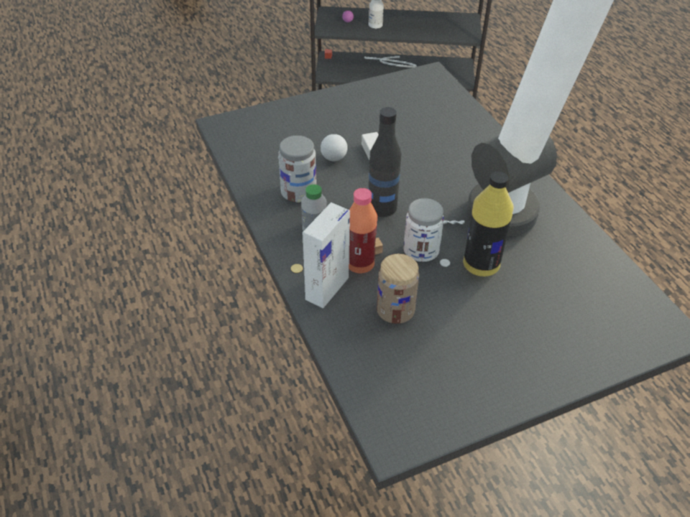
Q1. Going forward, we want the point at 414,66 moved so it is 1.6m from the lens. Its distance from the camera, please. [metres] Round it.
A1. around 3.1m

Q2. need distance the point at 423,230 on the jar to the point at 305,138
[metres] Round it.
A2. around 0.3m

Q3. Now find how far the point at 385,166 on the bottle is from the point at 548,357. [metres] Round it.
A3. around 0.5m

